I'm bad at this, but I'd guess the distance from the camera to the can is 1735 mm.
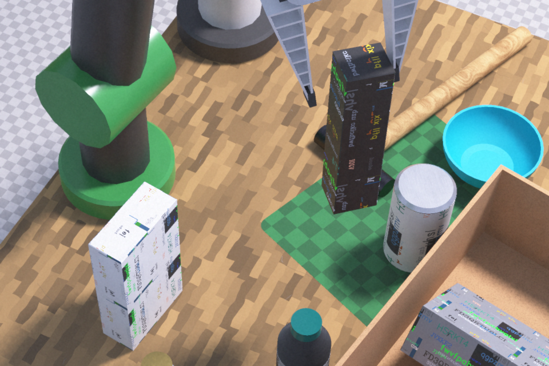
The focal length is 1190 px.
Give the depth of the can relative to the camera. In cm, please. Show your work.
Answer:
Real size ~ 6.4 cm
Endpoints: (389, 210), (448, 225)
Size in the image = sqrt((448 - 389)**2 + (225 - 210)**2) = 61 px
Distance from the camera = focal length * real size / size in the image = 1190 * 6.4 / 61 = 124.9 cm
